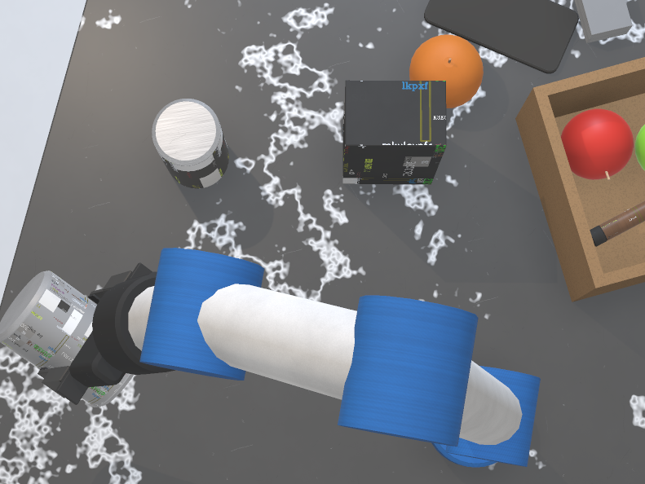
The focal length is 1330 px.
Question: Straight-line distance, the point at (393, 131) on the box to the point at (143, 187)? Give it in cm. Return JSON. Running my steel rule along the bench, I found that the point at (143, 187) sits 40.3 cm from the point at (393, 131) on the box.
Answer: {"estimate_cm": 40.3}

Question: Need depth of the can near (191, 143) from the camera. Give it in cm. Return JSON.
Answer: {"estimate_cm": 164.5}

